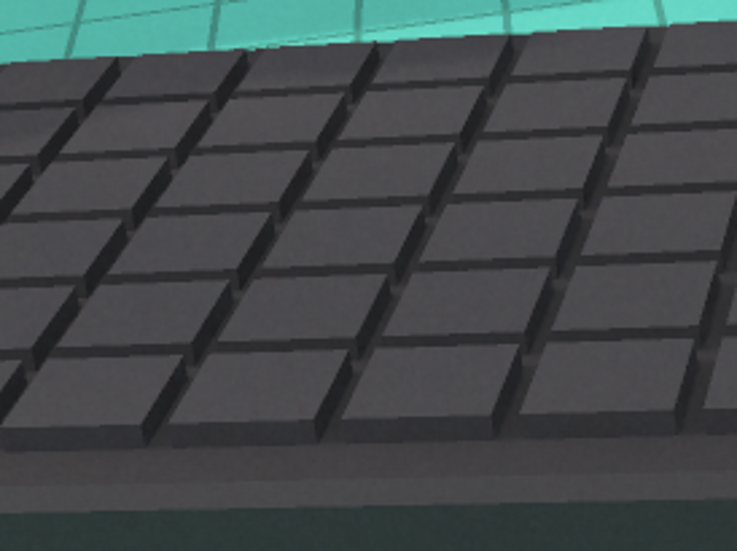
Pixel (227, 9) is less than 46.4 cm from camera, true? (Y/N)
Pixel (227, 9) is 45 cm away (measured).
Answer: Y
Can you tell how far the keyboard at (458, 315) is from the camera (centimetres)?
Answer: approximately 30.6 cm
